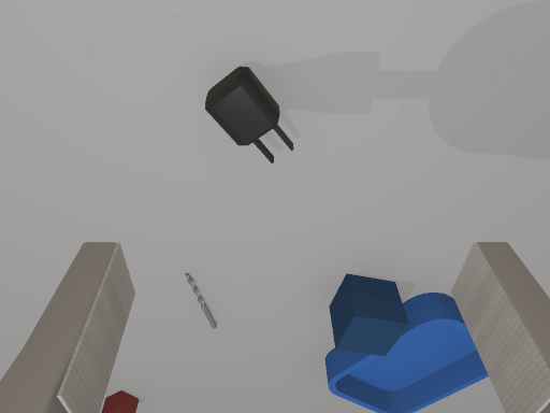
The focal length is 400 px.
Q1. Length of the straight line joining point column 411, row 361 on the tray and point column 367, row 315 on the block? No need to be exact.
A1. Straight line: 13 centimetres.

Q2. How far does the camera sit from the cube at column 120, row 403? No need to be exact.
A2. Somewhere near 37 centimetres.

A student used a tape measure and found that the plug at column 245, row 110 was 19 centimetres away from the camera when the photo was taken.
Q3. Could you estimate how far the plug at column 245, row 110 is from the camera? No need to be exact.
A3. The camera is 19 centimetres from the plug at column 245, row 110.

